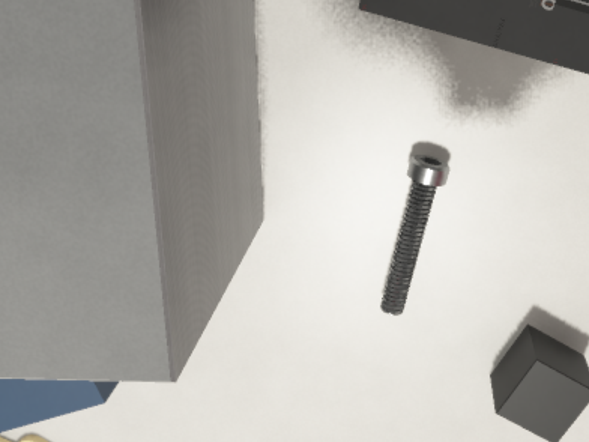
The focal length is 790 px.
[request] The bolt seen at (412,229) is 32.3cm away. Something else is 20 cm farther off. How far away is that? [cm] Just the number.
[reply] 52.3
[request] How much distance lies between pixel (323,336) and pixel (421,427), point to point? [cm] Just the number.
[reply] 6.6
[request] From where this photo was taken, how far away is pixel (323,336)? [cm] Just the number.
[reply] 36.1
